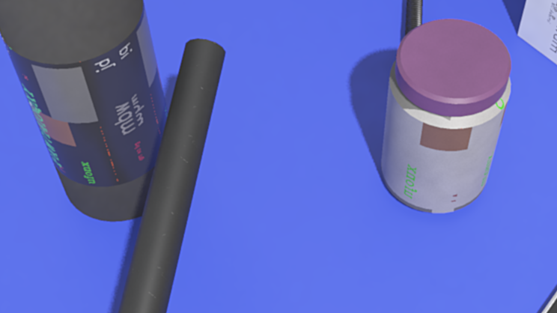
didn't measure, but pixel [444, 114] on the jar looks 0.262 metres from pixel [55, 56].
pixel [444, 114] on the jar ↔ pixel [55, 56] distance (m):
0.205
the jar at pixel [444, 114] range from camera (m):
0.487
